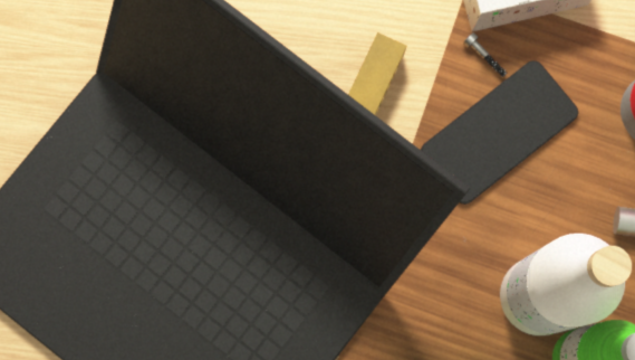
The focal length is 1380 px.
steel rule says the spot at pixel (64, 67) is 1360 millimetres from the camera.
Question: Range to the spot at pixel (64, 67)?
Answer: 1360 millimetres

